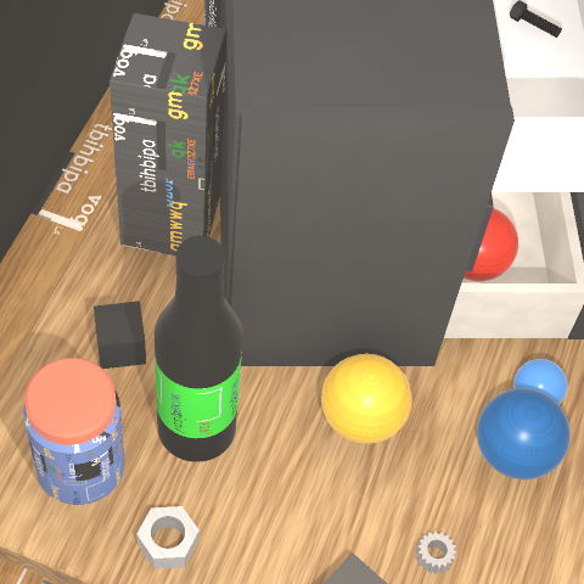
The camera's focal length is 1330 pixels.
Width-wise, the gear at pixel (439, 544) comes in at 27 millimetres.
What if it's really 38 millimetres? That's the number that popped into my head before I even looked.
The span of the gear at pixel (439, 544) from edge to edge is 27 millimetres.
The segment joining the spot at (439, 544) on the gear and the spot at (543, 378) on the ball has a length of 148 millimetres.
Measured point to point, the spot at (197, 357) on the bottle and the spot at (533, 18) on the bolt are 348 millimetres apart.
